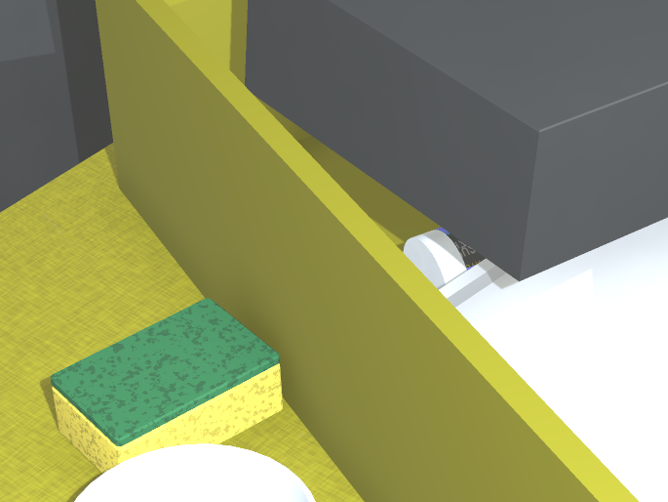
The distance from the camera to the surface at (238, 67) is 48.1 inches.
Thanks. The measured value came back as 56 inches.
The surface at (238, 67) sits 56 inches from the camera.
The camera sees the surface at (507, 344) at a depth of 47.3 inches.
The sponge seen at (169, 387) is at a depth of 47 inches.
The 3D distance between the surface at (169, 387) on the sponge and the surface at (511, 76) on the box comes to 11 inches.
